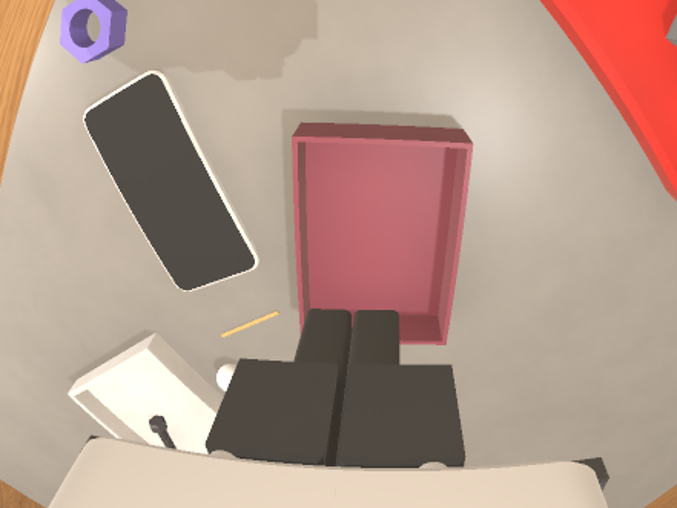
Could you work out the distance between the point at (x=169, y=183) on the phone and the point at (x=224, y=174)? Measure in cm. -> 3.8 cm
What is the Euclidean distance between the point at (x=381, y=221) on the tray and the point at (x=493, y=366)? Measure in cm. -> 16.1 cm
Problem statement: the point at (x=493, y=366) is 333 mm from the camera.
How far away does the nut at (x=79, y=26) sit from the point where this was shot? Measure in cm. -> 22.4 cm
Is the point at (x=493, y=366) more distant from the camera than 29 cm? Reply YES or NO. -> YES
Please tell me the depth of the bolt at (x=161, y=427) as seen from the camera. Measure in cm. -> 38 cm
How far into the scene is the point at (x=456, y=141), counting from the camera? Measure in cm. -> 22.4 cm
